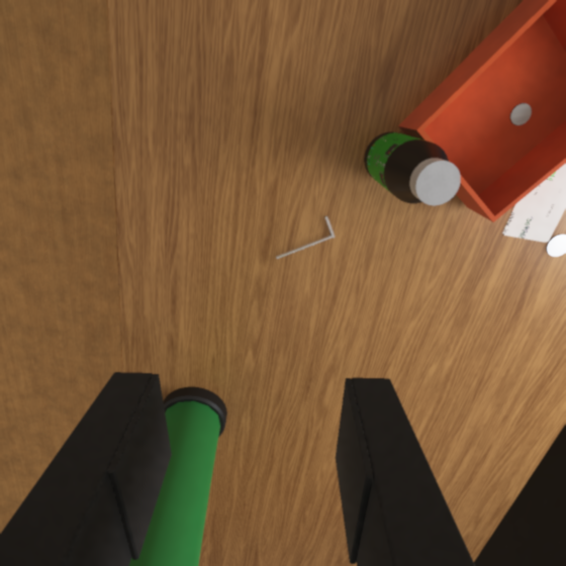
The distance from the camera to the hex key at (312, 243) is 40.5 centimetres.
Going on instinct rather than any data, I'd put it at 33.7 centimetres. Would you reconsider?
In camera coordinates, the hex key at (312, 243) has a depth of 40.5 centimetres.
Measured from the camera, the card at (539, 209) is 39.4 centimetres away.
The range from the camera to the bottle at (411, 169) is 26.7 centimetres.
